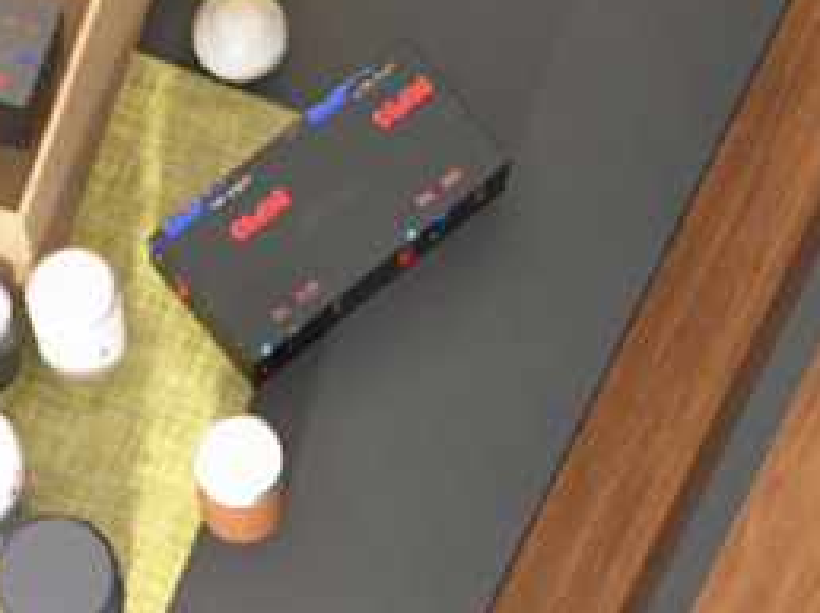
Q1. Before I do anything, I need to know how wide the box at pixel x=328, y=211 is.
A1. approx. 0.11 m

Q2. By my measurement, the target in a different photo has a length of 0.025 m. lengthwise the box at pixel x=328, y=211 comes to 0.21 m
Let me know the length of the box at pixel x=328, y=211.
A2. 0.21 m

